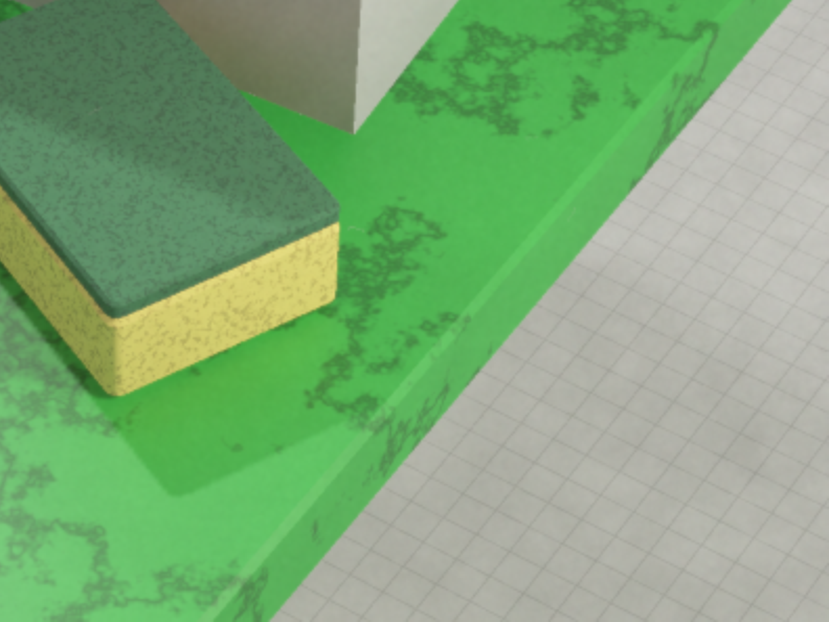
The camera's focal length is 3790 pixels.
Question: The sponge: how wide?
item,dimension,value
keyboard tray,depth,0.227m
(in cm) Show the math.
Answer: Distance: about 93.8 cm
Opposite edges: (9, 271), (235, 88)
Size in pixels = sqrt((235 - 9)^2 + (271 - 88)^2) = 291 px
Real size = distance * size in pixels / focal length = 93.8 * 291 / 3790 = 7.2 cm
